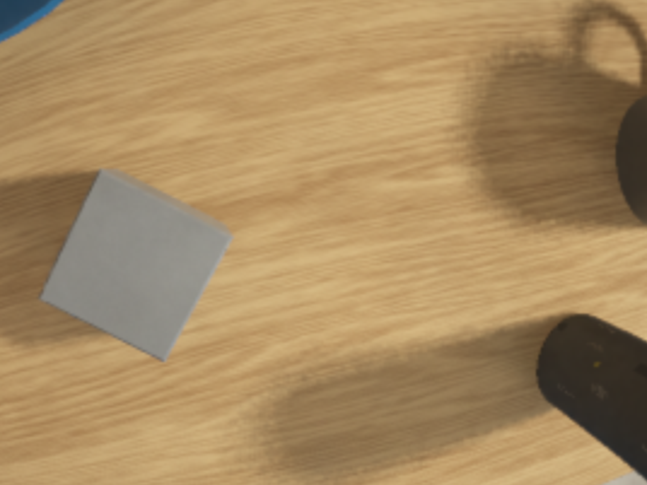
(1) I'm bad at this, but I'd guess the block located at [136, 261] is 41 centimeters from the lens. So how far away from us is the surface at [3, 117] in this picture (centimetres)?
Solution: 21.9
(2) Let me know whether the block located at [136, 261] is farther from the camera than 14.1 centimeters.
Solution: Yes.
